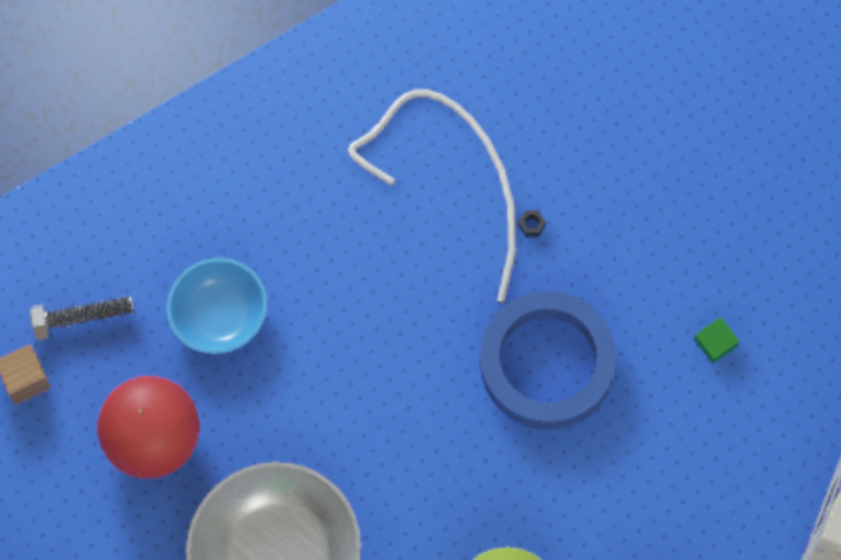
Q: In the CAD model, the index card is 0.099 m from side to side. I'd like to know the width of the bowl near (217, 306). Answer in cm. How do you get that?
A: Depth ≈ 179.4 cm
Edges: (168, 306), (265, 306)
Size in the image = 265 - 168 = 97 px
Focal length ≈ 2270 px
True size = depth · size in the image / focal length = 179.4 · 97 / 2270 = 7.7 cm
